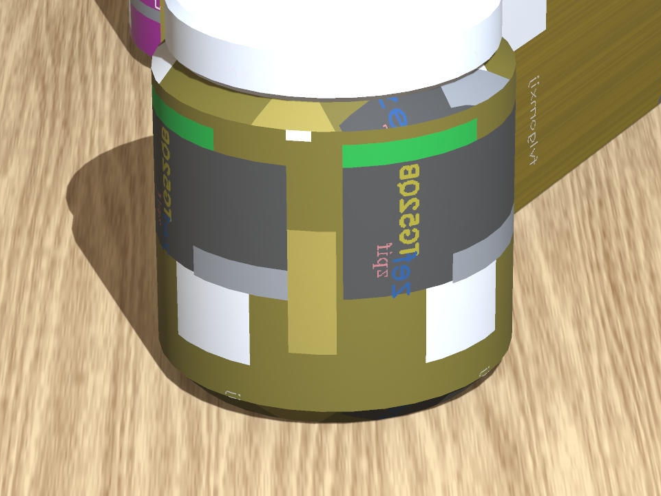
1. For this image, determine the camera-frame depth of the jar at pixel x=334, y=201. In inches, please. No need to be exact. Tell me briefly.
Somewhere near 35 in.
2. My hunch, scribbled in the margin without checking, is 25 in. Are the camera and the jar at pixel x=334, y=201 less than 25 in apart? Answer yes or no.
no
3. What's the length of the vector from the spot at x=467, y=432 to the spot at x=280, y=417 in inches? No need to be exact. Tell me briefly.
Around 2 in, point to point.
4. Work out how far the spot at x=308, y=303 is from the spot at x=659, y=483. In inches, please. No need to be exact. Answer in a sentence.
I get 4 in.
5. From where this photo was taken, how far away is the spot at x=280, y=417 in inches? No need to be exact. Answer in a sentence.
The spot at x=280, y=417 sits about 36 in away.
